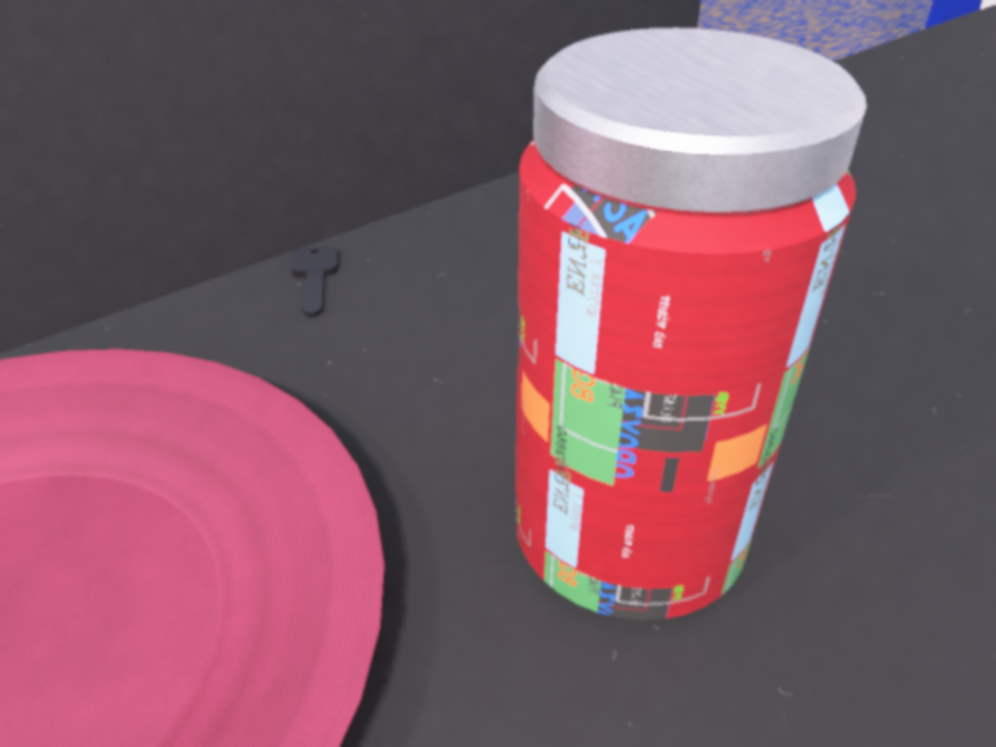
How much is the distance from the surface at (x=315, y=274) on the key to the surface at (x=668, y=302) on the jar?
23.7 cm

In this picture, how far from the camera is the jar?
15.5 cm

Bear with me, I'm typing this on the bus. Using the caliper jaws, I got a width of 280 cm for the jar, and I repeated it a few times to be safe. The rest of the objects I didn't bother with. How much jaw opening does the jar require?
About 6.4 cm, going by the photo. Is 280 cm a typo?

